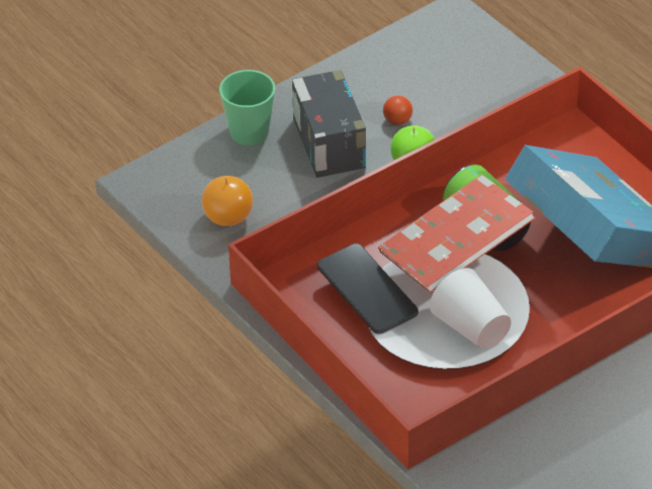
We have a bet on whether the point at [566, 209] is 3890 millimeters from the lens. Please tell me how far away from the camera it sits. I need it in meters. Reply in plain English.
In camera coordinates, the point at [566, 209] has a depth of 3.39 meters.

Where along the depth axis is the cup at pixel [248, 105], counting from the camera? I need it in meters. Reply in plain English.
The cup at pixel [248, 105] sits 3.68 meters from the camera.

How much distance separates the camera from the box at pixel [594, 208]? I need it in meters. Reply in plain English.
The camera depth at the box at pixel [594, 208] is 3.35 meters.

